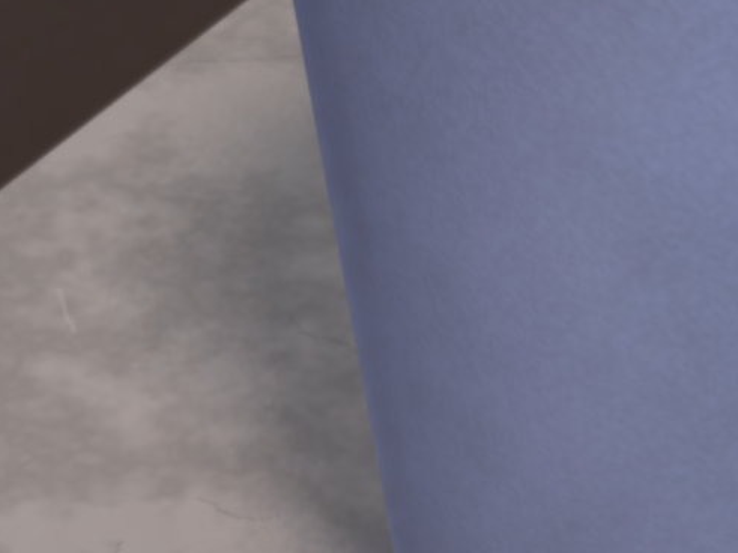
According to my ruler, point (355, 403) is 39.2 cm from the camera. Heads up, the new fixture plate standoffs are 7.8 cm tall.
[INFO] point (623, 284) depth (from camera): 26.7 cm.
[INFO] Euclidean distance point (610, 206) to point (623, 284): 0.8 cm.
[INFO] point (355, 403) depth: 39.2 cm.
